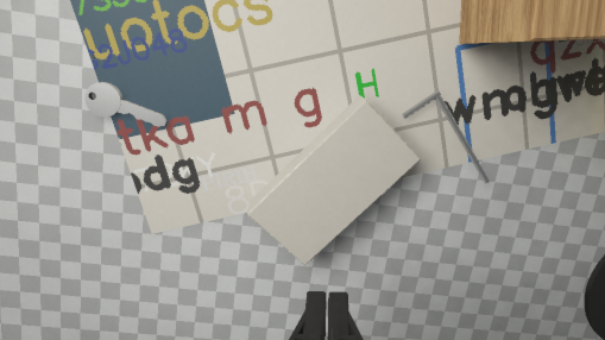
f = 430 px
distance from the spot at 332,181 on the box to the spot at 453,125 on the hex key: 0.08m
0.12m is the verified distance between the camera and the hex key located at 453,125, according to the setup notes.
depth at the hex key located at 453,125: 0.12m
